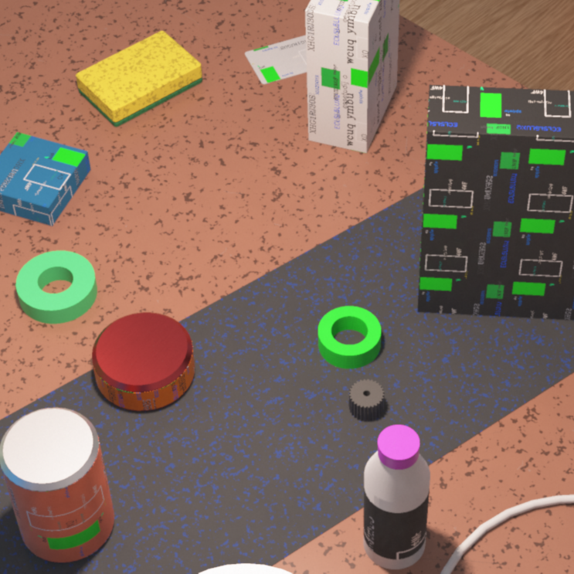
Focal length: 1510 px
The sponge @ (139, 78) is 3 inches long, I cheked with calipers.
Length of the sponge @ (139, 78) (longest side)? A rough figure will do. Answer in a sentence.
It's 3 inches, as stated.
